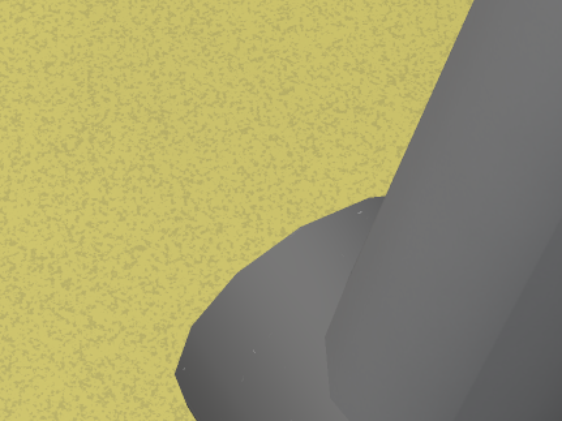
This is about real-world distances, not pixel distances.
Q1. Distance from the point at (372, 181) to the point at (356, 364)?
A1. 20.2 cm

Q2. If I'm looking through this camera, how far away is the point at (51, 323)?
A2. 61.2 cm

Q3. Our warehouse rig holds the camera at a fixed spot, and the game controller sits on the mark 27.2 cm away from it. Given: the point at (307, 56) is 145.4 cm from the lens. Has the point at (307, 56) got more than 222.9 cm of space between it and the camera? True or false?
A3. false

